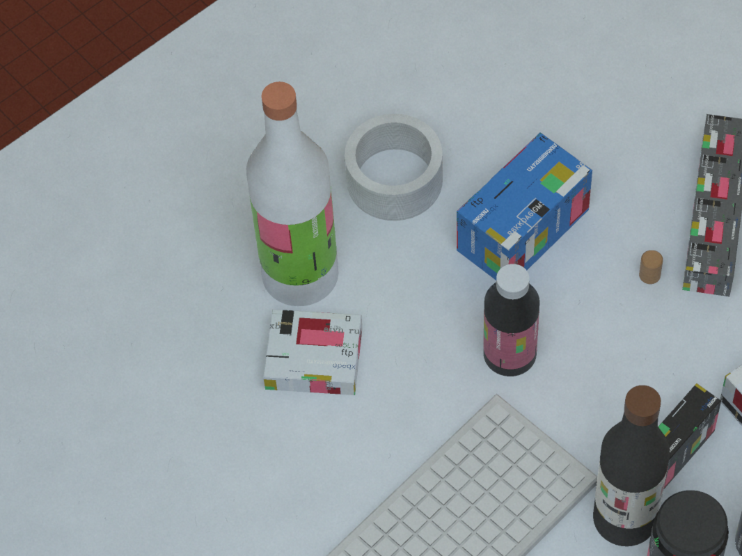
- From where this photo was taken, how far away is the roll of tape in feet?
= 7.3
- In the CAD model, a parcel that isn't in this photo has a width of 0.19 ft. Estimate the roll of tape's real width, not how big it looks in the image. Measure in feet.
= 0.3
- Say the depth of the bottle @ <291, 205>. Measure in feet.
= 6.5
